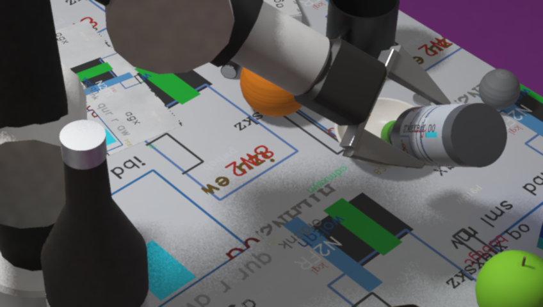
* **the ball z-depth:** 129.8 centimetres
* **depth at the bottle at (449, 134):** 102.6 centimetres
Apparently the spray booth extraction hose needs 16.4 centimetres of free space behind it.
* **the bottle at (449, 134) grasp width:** 5.1 centimetres
